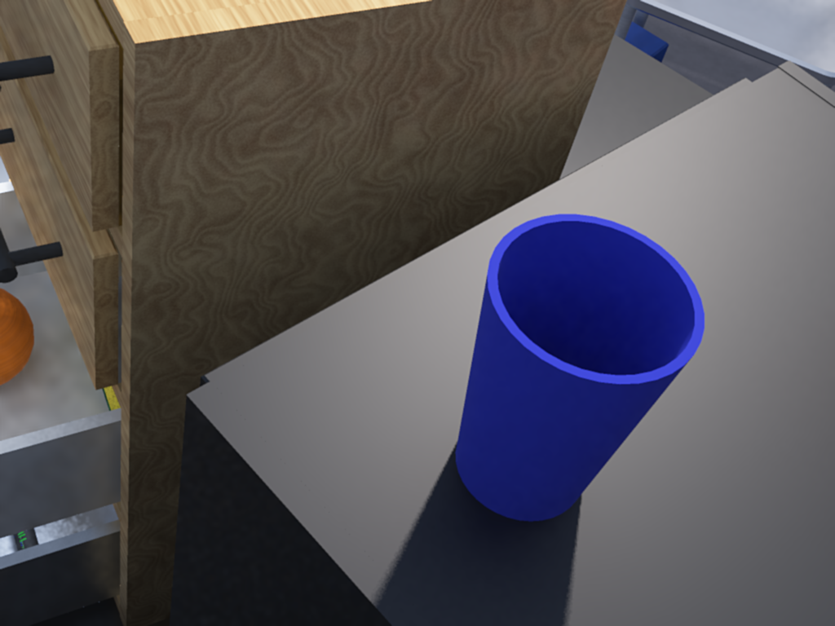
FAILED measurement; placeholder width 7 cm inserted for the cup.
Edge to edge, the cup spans 6 cm.
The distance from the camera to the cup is 40 cm.
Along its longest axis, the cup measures 10 cm.
